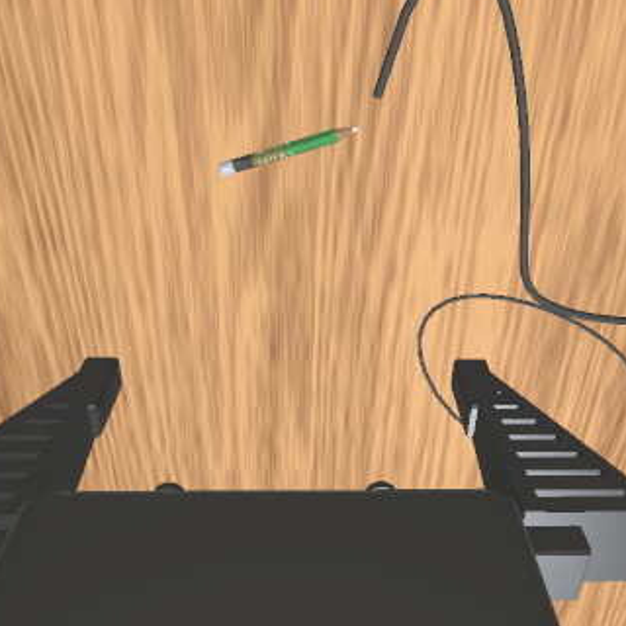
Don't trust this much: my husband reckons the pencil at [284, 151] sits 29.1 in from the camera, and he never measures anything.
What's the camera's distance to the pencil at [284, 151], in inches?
15 in

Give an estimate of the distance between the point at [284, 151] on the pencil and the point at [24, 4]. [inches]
6.6 in

